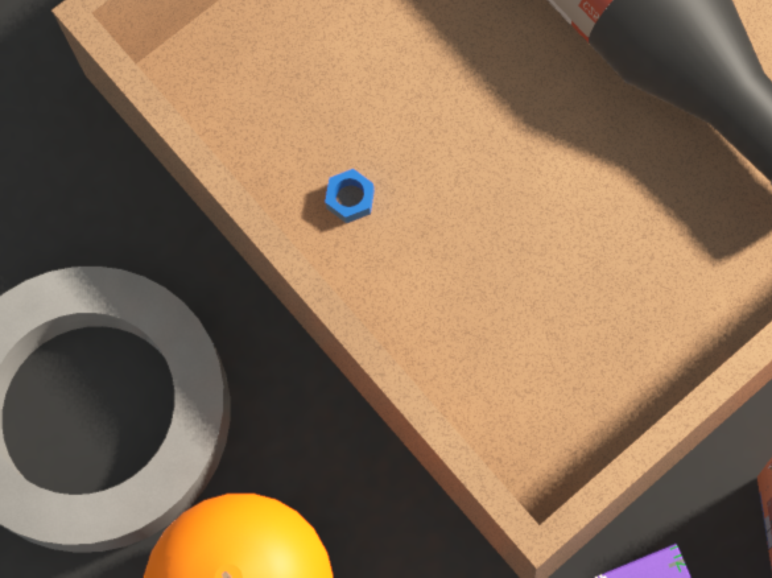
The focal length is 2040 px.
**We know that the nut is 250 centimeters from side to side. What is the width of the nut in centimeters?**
250 centimeters can't be right. It looks like about 2 centimeters.

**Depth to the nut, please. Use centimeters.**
88.2 centimeters

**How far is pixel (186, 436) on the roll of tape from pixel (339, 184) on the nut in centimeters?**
12.8 centimeters

